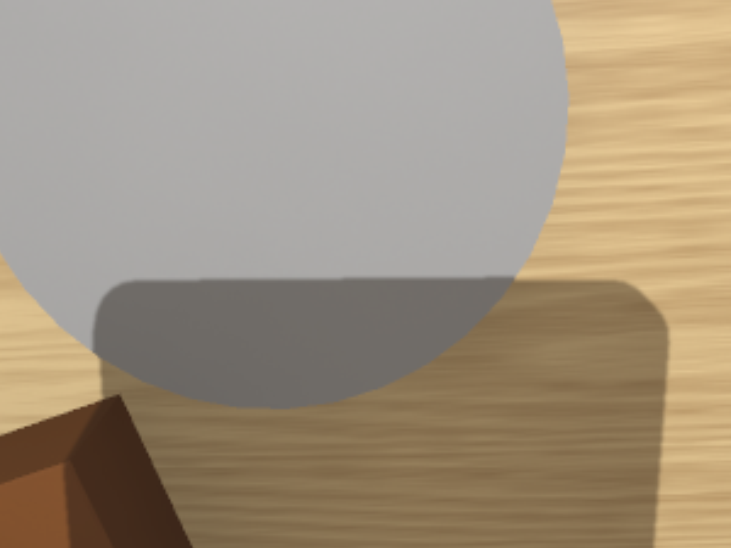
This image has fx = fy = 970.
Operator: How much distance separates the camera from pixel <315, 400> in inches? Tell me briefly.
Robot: 5.8 in.
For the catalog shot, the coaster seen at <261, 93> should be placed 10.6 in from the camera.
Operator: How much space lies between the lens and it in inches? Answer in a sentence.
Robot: That's 5.3 in.
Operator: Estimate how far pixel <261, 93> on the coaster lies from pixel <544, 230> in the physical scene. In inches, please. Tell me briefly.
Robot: Just about 1.8 in.
